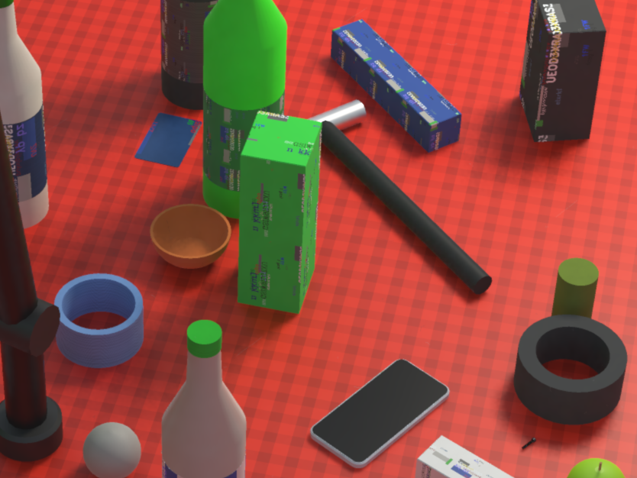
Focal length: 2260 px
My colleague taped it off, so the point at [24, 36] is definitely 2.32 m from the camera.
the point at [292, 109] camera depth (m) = 2.25
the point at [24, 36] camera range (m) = 2.32
